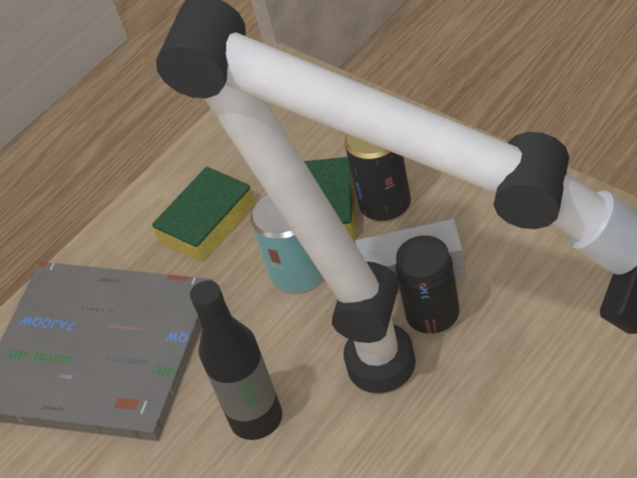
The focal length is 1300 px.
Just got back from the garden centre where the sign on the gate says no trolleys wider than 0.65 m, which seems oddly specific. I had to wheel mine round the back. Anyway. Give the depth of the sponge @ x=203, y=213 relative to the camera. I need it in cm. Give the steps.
True size: about 7.9 cm
Endpoints: (181, 193), (227, 234)
Size in pixels = sqrt((227 - 181)^2 + (234 - 193)^2) = 62 px
Distance = focal length * true size / size in pixels = 1300 * 7.9 / 62 = 165.6 cm
